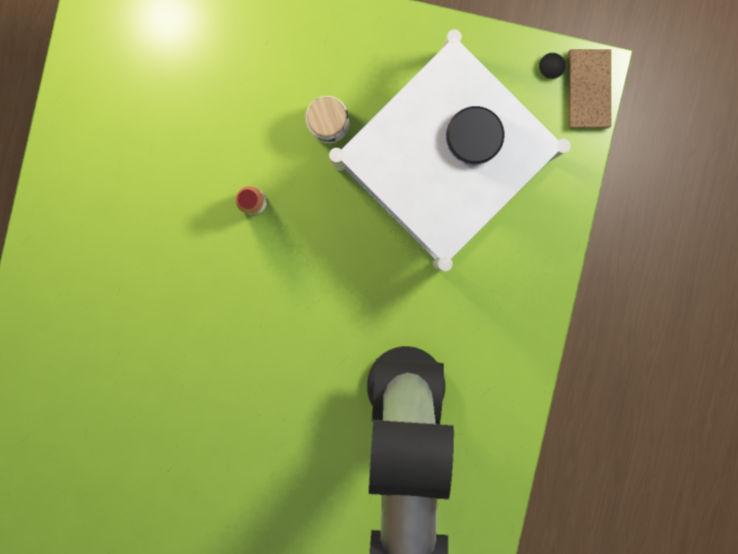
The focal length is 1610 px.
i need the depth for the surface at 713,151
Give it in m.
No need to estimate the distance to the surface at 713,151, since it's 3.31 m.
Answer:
3.31
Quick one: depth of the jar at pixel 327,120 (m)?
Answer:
2.45
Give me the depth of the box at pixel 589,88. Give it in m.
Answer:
2.53
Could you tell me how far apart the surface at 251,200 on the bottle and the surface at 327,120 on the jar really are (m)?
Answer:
0.17
